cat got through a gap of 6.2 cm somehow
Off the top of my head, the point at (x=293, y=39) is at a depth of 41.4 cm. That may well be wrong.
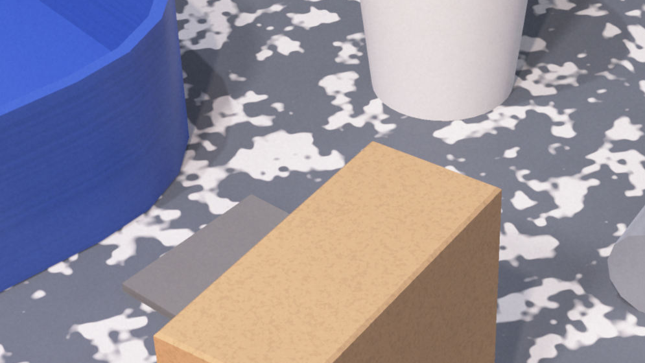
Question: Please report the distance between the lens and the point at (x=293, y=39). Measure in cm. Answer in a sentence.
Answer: I'd estimate 54.2 cm.

